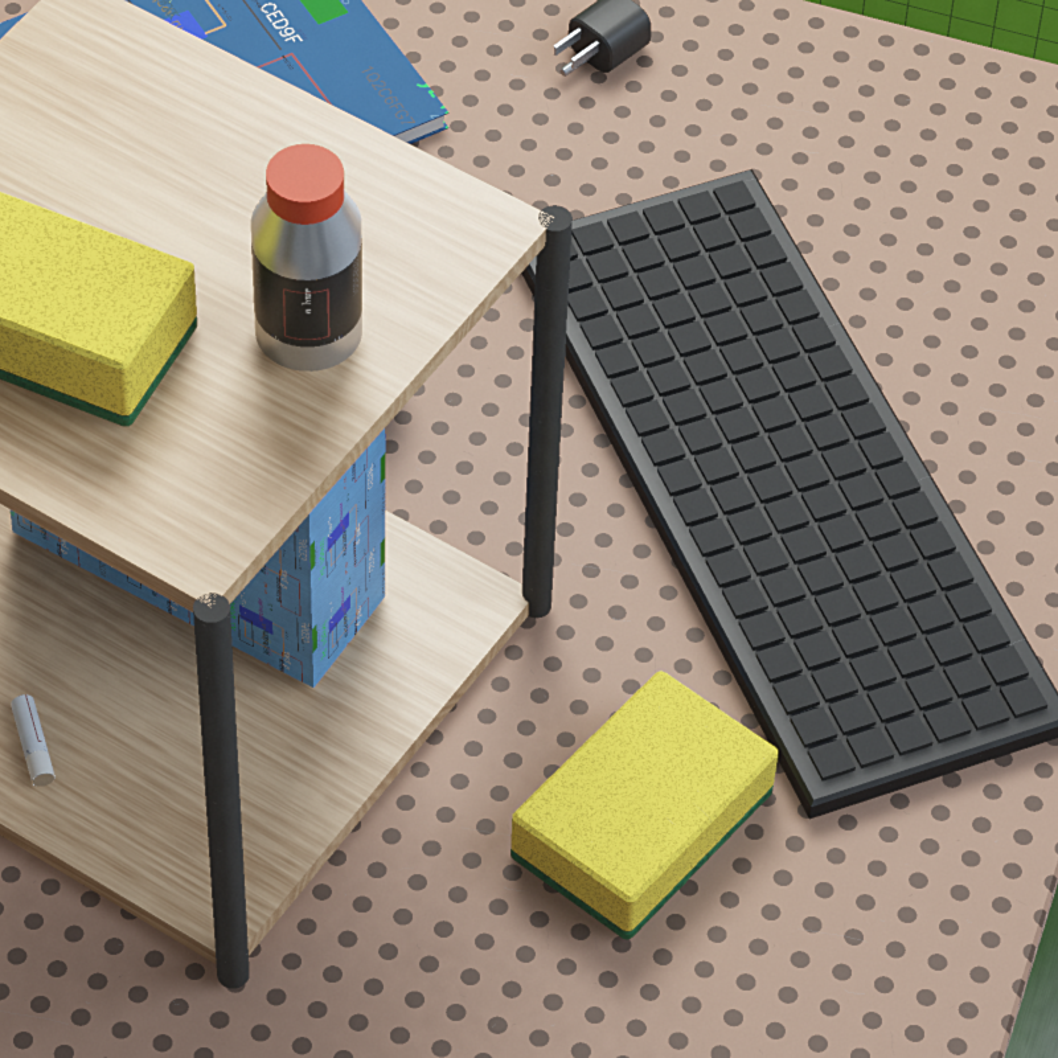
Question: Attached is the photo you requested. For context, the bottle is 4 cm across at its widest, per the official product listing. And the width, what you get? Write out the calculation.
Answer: True span = 4.0 cm (from the question)
So the width is 4.0 cm.
